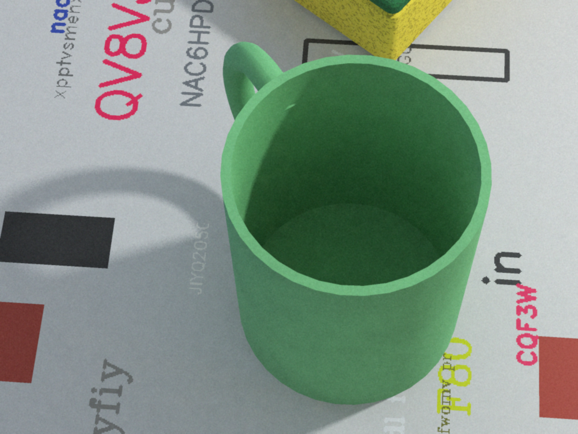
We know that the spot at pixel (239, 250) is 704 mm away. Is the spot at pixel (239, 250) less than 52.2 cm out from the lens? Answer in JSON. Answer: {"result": false}
